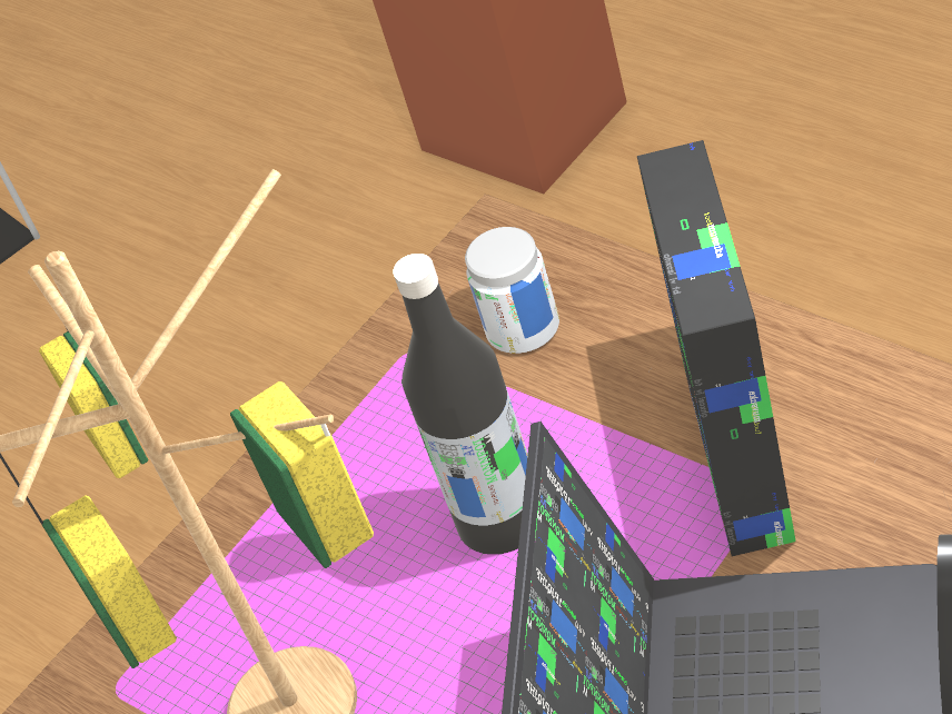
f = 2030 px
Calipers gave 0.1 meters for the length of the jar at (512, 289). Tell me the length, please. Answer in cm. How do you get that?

Actual size = 10.0 cm (your figure)
So the length is 10.0 cm.
